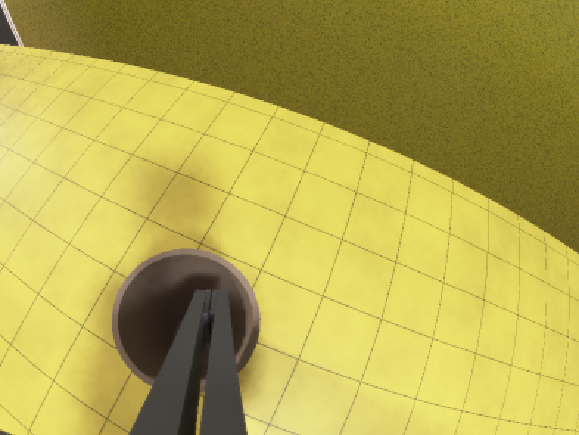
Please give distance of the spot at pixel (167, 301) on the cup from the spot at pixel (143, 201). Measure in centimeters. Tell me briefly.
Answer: Roughly 11.2 centimetres.
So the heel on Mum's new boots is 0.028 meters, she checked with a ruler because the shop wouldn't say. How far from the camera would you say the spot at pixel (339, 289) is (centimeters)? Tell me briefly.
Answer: 24.3 centimetres or so.
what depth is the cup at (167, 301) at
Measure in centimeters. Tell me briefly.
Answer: Maybe 17.4 centimetres.
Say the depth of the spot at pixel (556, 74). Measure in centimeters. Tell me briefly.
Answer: Roughly 36.9 centimetres.
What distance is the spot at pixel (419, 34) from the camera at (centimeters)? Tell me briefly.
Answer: It's roughly 43.4 centimetres from the lens.
